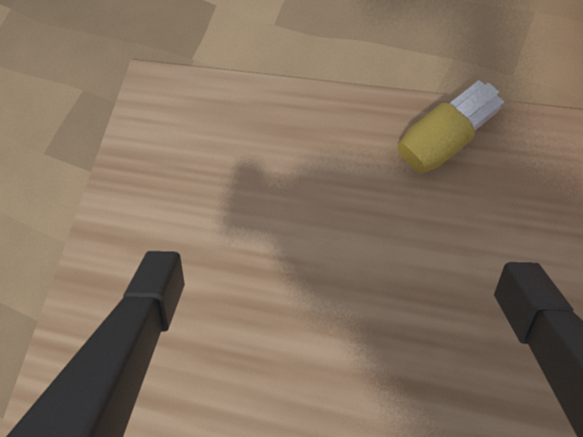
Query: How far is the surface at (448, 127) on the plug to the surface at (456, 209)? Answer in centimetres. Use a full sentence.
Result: Taking depth into account, the surface at (448, 127) on the plug and the surface at (456, 209) are 2.8 cm apart.
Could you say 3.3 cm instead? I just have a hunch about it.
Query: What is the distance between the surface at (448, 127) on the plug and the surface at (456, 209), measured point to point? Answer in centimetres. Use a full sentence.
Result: Between the surface at (448, 127) on the plug and the surface at (456, 209), the distance is 2.8 cm.
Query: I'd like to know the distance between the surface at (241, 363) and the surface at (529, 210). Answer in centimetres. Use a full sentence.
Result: Between the surface at (241, 363) and the surface at (529, 210), the distance is 10.7 cm.
